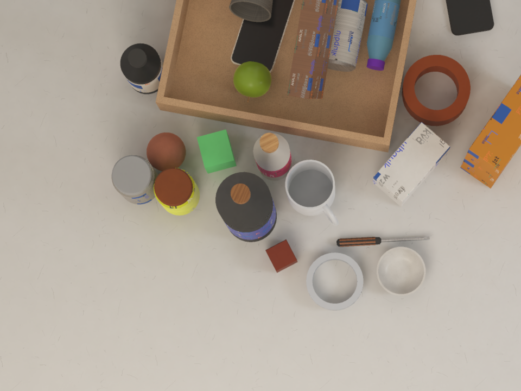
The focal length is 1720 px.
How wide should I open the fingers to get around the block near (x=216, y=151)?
approx. 0.05 m

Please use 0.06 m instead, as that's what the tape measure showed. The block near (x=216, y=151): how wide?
0.06 m

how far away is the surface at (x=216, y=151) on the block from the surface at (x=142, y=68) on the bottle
approx. 0.22 m

